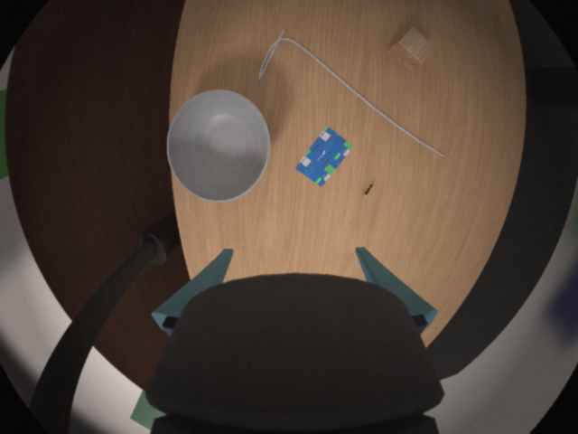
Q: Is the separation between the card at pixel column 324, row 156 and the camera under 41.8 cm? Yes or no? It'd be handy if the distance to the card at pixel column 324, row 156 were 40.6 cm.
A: yes
